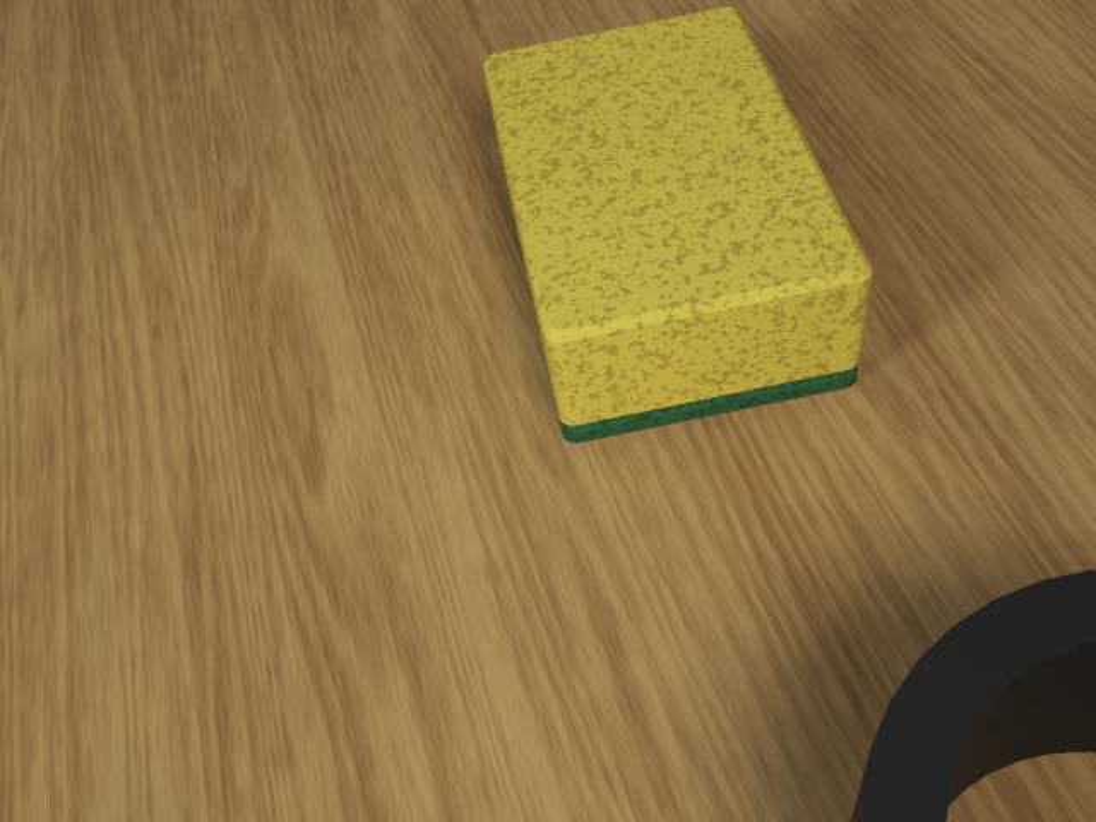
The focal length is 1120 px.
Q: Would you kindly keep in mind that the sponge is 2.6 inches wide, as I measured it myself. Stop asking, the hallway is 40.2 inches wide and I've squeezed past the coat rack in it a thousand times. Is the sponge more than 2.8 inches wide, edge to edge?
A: No
